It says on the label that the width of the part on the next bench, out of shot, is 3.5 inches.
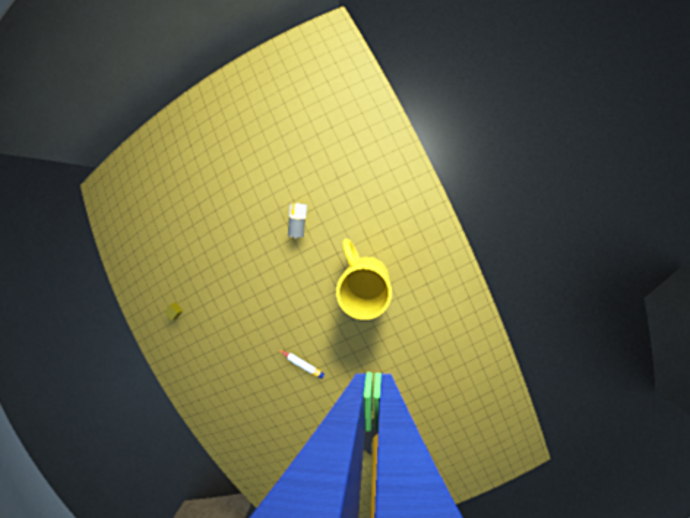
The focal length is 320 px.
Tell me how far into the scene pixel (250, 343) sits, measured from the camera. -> It's 21.6 inches away.
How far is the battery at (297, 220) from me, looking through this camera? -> Looks like 19.3 inches.
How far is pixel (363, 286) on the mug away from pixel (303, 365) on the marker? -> Somewhere around 6.8 inches.
